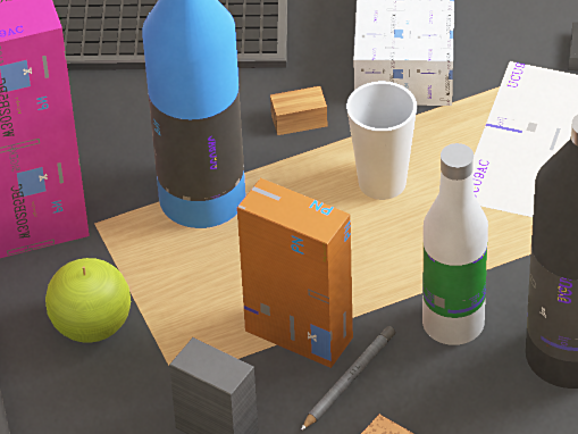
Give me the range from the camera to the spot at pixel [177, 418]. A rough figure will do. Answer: 2.4 m
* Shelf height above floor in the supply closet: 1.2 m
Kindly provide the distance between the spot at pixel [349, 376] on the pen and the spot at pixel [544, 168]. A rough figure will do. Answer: 0.3 m
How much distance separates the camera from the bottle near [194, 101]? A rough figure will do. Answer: 2.4 m
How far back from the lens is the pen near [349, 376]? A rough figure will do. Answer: 2.4 m
